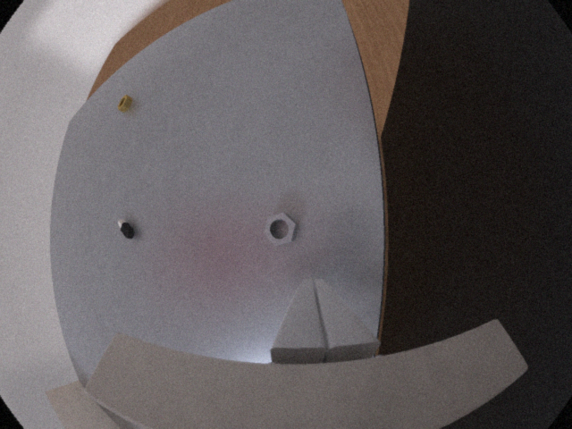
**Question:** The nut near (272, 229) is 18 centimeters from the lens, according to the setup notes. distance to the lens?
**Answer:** 18 centimeters

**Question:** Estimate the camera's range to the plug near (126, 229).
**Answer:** 23.7 centimeters

